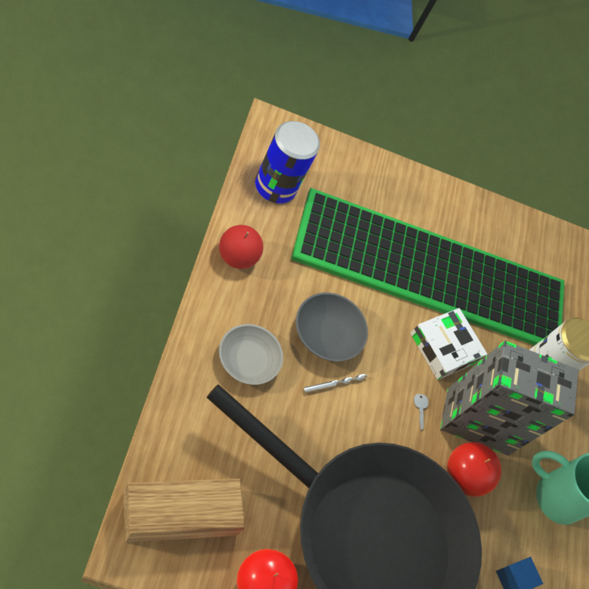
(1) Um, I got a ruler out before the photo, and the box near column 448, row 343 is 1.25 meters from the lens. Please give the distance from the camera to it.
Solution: 1.25 meters
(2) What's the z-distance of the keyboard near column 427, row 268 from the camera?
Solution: 1.32 meters
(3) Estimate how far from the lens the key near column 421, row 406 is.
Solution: 1.22 meters
